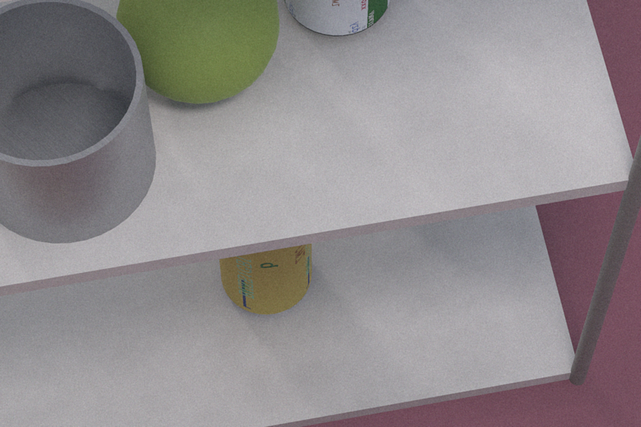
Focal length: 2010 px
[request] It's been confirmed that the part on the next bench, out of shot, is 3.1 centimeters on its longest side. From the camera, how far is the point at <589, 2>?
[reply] approx. 127.1 centimeters
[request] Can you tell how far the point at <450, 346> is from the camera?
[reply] approx. 115.5 centimeters
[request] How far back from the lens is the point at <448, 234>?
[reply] approx. 118.7 centimeters
